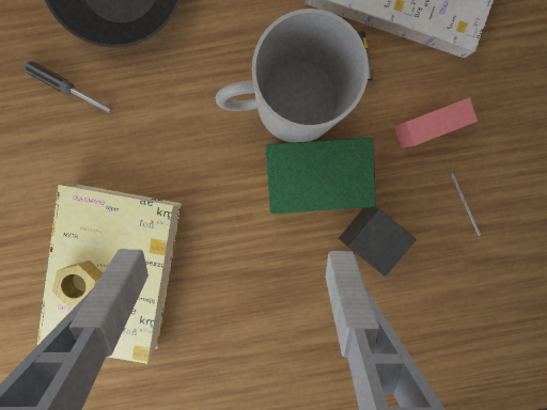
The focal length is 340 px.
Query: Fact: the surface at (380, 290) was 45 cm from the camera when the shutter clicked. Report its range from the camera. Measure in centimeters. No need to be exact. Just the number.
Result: 45
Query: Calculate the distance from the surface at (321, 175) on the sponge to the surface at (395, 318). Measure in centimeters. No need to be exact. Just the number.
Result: 22
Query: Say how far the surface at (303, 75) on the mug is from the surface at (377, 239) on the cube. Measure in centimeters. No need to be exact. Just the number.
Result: 22
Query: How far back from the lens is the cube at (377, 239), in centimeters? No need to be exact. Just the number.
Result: 39
